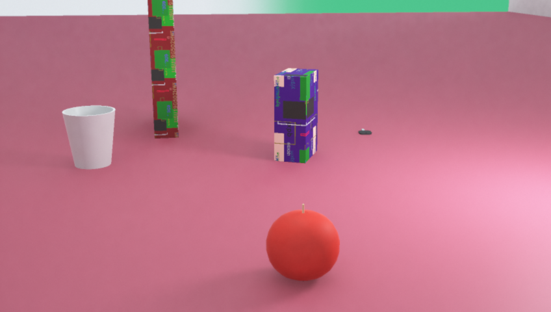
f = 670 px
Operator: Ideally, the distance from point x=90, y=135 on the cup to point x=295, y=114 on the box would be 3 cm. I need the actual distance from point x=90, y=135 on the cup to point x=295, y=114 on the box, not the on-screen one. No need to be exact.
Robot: 36 cm
